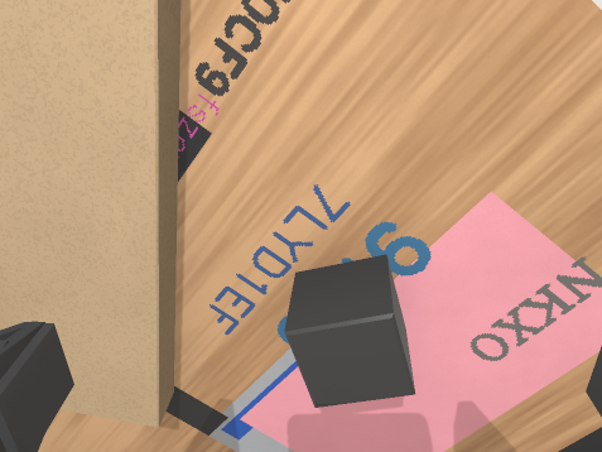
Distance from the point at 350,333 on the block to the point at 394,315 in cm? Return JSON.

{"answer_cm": 1.8}

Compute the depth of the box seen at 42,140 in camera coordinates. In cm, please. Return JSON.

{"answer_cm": 16.6}

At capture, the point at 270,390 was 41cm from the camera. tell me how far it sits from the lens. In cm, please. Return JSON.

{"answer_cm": 41}

